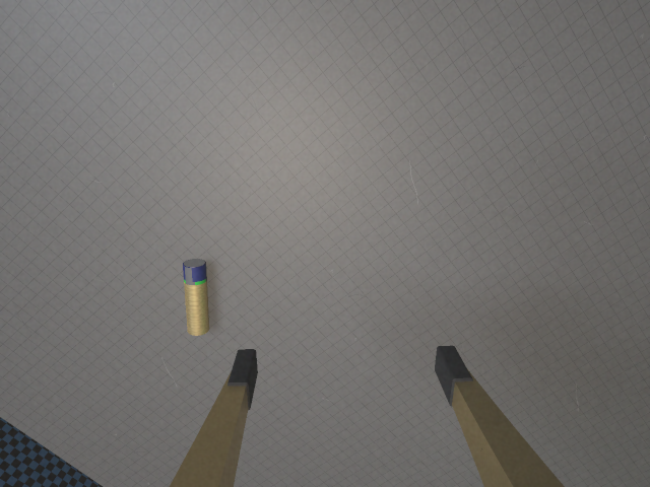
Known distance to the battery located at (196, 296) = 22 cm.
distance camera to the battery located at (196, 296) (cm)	22
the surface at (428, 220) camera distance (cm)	21.9
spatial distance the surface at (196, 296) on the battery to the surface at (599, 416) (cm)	27.8
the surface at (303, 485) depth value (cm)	29
